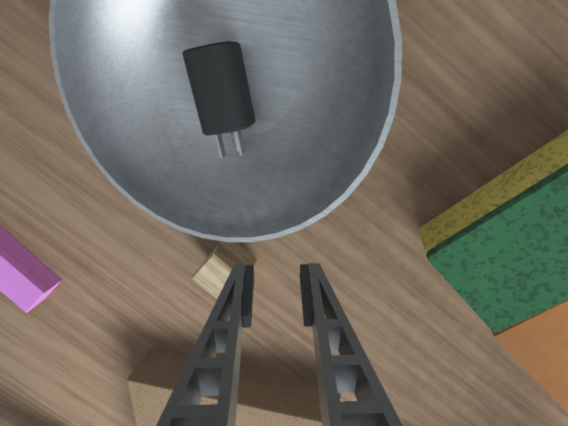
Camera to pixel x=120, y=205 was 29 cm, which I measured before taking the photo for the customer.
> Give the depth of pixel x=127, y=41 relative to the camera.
21.9 cm
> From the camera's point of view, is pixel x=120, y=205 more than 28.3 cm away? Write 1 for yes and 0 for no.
1
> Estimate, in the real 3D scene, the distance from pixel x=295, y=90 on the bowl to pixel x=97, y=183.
17.6 cm
